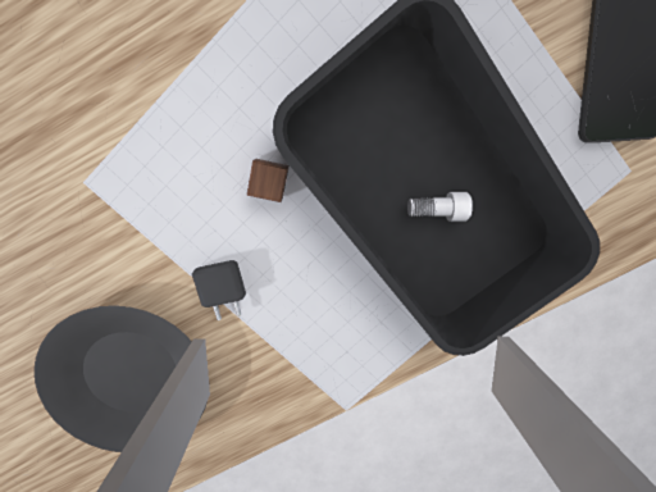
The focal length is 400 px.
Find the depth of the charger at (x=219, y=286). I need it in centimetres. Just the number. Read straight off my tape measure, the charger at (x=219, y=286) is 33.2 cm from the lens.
33.2
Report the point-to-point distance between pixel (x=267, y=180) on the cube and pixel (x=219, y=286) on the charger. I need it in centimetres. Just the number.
10
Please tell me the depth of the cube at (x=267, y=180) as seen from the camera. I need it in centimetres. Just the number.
30
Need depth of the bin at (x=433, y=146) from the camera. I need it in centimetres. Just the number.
32.3
